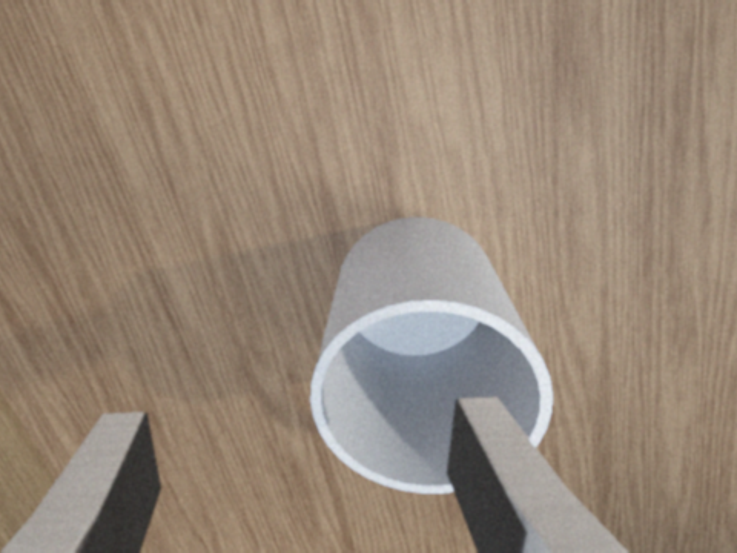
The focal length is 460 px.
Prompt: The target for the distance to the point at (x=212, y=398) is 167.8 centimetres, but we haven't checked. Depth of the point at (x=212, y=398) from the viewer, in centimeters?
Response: Around 24.8cm.

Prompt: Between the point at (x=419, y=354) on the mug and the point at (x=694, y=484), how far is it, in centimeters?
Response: Around 16cm.

